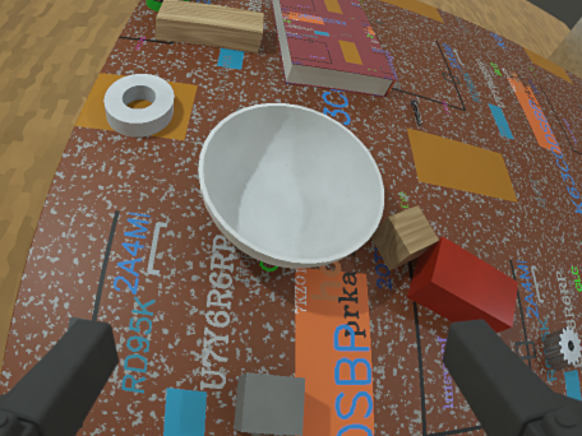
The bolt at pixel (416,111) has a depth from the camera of 17.3 in.
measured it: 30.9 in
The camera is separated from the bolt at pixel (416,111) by 30.9 in.
